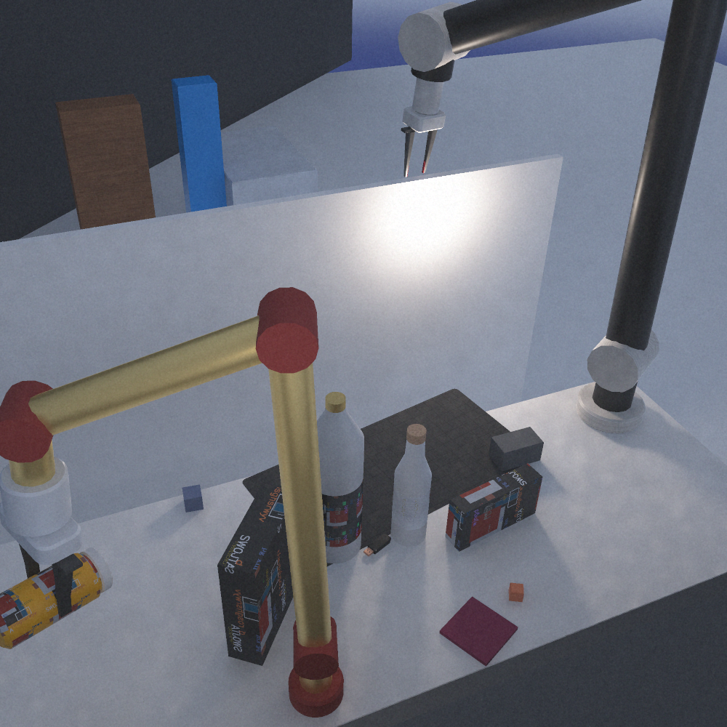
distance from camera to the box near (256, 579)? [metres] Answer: I'd say 1.082 m.
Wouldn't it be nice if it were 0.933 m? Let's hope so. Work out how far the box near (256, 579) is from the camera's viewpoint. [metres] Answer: The depth is 1.082 m.
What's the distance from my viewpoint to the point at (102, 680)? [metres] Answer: I'd say 1.167 m.
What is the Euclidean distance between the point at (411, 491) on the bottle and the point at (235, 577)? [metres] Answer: approx 0.337 m
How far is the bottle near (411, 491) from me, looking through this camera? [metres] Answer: Somewhere near 1.304 m.
